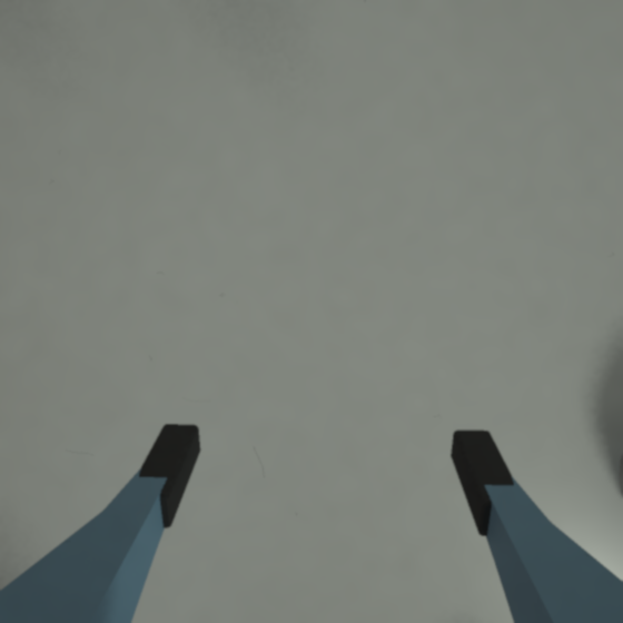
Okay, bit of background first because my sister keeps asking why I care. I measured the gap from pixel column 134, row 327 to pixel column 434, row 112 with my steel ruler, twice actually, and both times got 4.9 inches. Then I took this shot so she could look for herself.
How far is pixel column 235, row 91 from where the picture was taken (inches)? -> 6.2 inches
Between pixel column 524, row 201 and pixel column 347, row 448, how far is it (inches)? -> 4.3 inches
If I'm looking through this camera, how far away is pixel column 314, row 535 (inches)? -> 8.4 inches
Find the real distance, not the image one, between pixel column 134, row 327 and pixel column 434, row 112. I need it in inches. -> 4.9 inches
